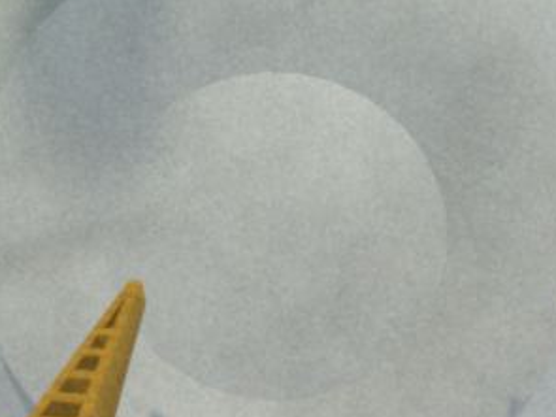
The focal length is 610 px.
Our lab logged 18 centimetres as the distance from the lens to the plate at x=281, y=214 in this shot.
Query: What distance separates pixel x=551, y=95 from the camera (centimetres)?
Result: 15.4 centimeters.
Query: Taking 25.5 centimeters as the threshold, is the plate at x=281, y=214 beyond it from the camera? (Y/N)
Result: N.
